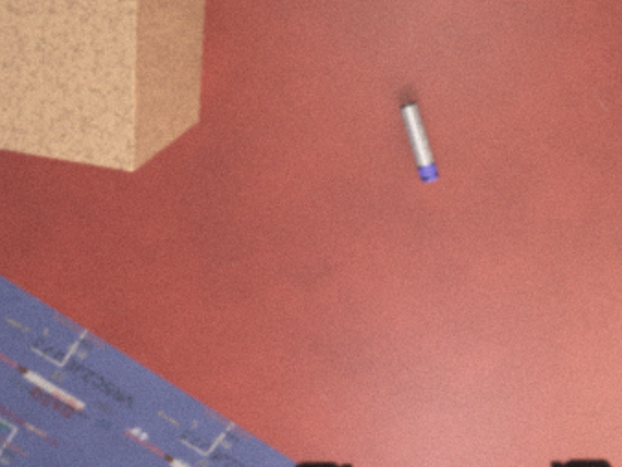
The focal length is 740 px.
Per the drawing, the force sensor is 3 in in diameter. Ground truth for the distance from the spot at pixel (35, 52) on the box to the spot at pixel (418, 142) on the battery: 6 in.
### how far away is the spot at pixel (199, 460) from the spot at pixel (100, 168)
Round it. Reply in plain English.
As the crow flies, the spot at pixel (100, 168) to the spot at pixel (199, 460) is 31 in.

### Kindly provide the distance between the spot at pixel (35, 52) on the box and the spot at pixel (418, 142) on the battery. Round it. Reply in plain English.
Measured in 3D, the distance from the spot at pixel (35, 52) on the box to the spot at pixel (418, 142) on the battery is 6 in.

